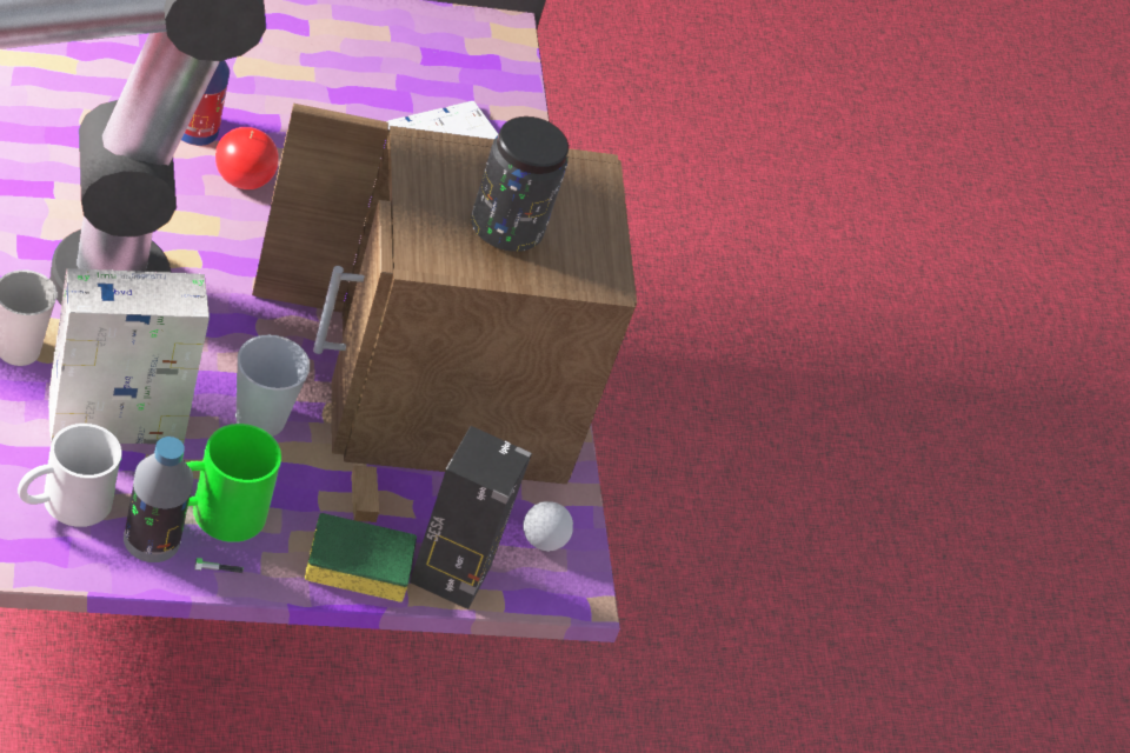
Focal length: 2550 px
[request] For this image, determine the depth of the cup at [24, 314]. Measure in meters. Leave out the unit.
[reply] 2.86
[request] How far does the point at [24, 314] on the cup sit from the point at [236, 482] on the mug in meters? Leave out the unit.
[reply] 0.32
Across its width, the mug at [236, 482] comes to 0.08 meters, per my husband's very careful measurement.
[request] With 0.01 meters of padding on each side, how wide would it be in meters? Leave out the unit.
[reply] 0.1
